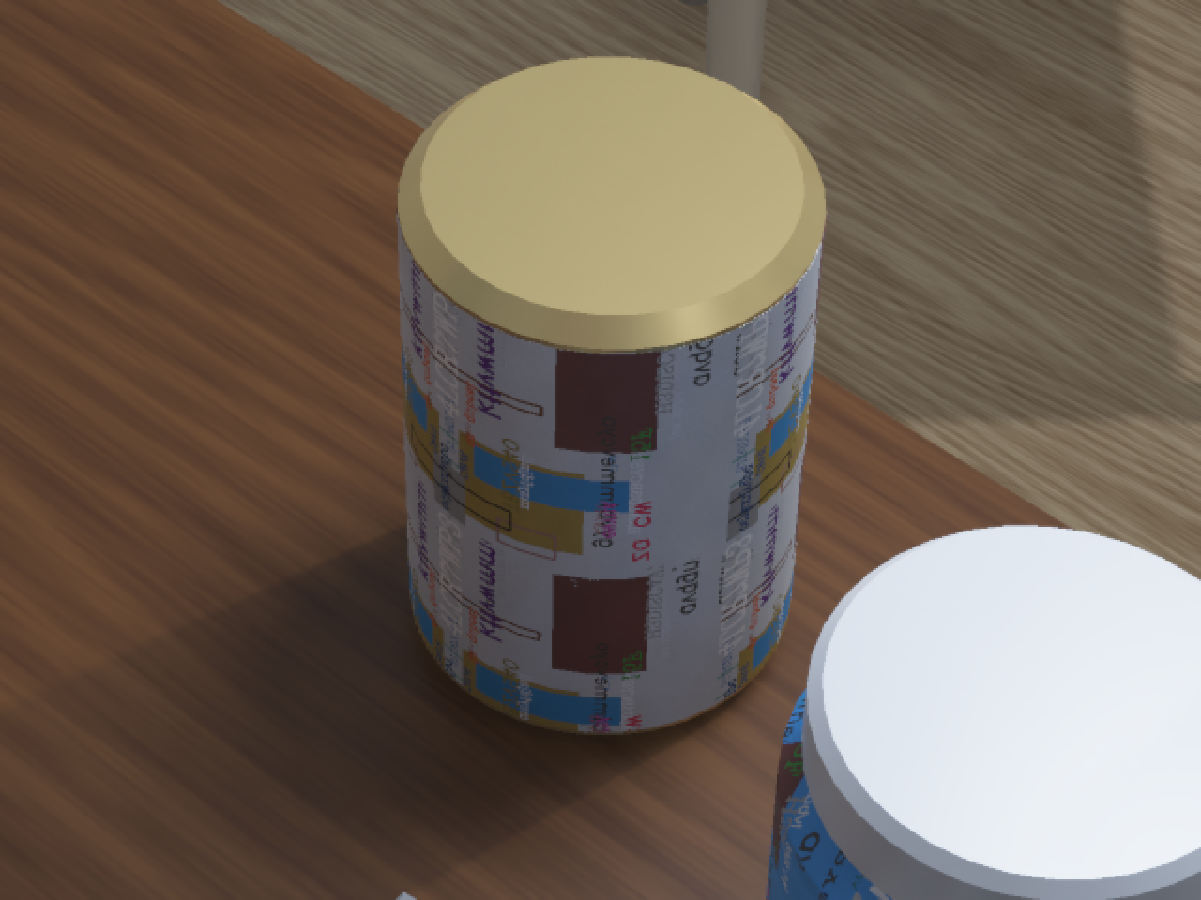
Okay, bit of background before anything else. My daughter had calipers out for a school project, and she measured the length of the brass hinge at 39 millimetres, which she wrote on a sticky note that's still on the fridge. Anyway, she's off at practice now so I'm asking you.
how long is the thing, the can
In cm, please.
~12.6 cm.
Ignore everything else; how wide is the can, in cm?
~7.2 cm.
